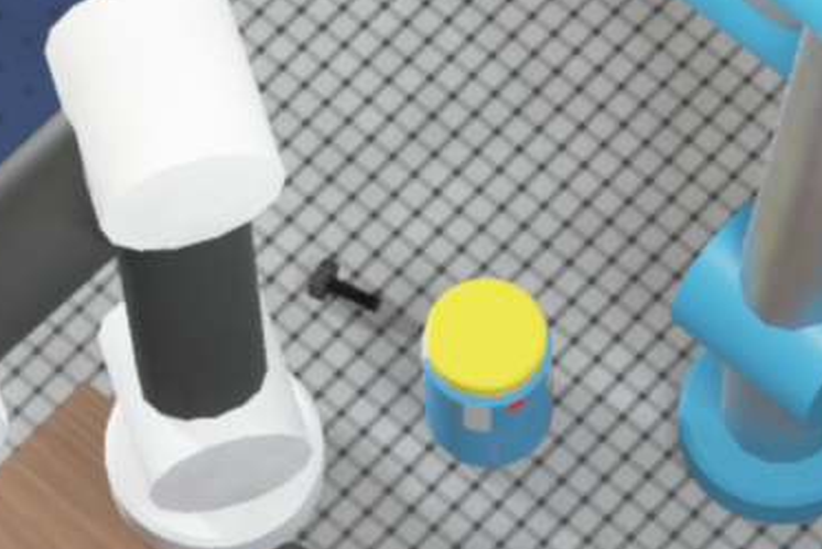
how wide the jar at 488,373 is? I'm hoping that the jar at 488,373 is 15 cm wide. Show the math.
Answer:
Depth ≈ 301.8 cm
Edges: (424, 372), (552, 372)
Size in the image = 552 − 424 = 128 px
Focal length ≈ 5510 px
Actual size = depth × size in the image / focal length = 301.8 × 128 / 5510 = 7.0 cm
